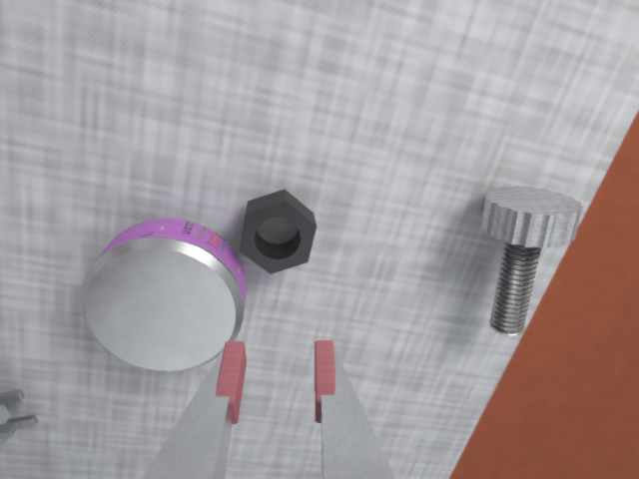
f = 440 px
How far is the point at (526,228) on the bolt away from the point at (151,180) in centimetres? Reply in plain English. About 19.8 centimeters.
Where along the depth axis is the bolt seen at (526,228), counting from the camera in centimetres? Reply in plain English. Estimated at 22 centimeters.
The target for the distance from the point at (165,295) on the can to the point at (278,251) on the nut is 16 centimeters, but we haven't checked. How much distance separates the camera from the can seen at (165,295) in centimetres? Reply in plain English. The camera is 22.6 centimeters from the can seen at (165,295).
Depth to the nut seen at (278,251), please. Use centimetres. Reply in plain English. About 24.9 centimeters.
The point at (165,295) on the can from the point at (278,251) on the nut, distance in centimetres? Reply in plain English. My estimate is 6.5 centimeters.
